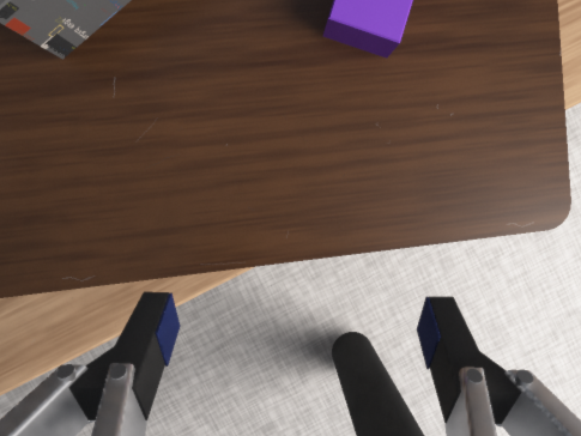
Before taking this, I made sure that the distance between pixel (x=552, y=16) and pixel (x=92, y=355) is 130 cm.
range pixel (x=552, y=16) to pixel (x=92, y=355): 130 cm
